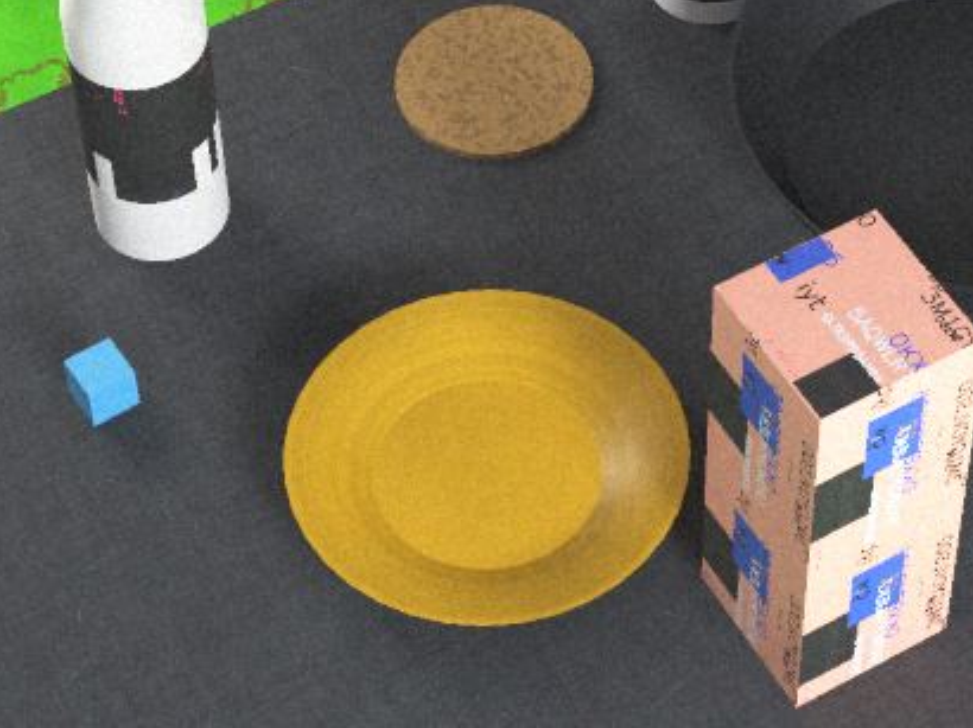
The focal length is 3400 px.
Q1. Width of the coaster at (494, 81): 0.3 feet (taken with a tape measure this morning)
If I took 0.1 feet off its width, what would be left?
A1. 0.2 feet.

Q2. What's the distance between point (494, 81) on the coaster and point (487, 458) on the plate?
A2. 0.7 feet.

